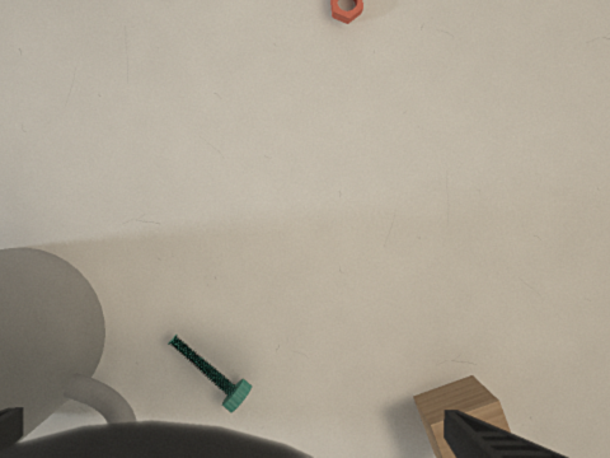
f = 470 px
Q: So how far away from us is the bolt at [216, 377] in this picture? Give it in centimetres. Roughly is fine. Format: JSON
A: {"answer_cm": 20}
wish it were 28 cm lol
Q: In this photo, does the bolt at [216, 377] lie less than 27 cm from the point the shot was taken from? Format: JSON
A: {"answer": true}
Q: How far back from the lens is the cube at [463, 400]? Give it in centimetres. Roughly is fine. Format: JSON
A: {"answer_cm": 20}
